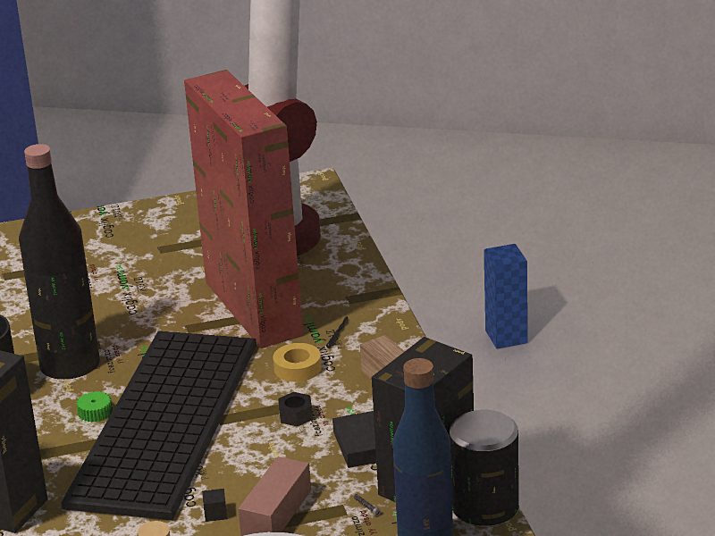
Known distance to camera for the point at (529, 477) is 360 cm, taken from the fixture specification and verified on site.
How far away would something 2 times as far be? 720 cm.
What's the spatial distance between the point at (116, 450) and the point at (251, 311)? 29 cm.
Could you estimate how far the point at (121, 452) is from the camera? 223 cm.
